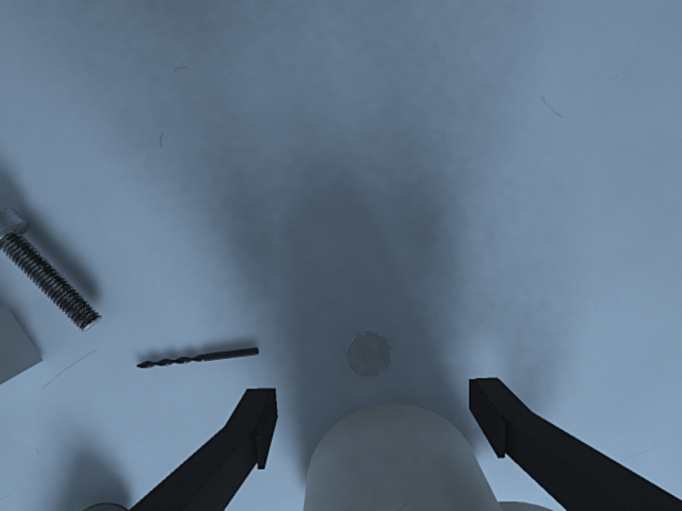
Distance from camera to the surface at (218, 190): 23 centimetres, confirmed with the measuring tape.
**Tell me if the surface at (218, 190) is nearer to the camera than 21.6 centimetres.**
no

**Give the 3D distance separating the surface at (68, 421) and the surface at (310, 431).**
14.1 centimetres

